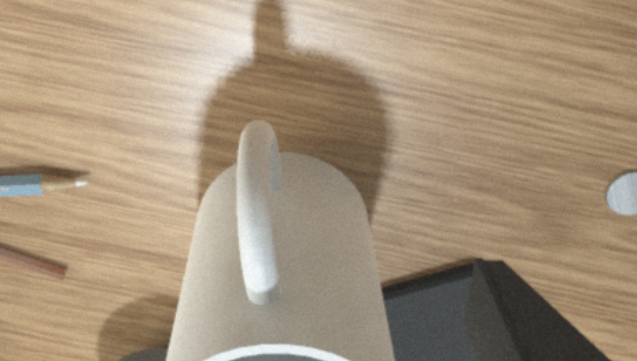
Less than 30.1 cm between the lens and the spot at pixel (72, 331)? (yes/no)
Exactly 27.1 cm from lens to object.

yes

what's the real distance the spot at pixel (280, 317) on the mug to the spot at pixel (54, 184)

Straight-line distance, the spot at pixel (280, 317) on the mug to the spot at pixel (54, 184): 10.9 cm.

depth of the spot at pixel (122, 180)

Measured from the camera, the spot at pixel (122, 180) is 24 cm away.

